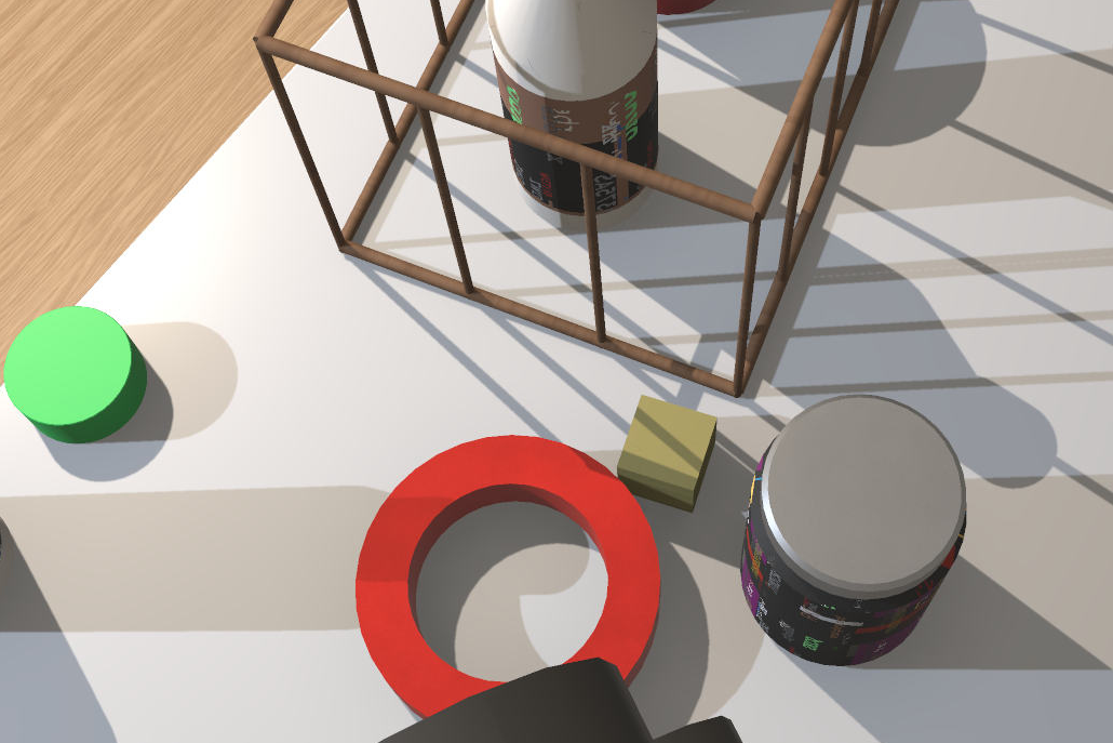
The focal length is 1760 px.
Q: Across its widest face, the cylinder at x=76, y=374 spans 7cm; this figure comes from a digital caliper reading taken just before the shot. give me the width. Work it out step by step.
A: Actual size ≈ 7.0 cm (given)
No estimate is needed, so the answer is 7.0 cm.
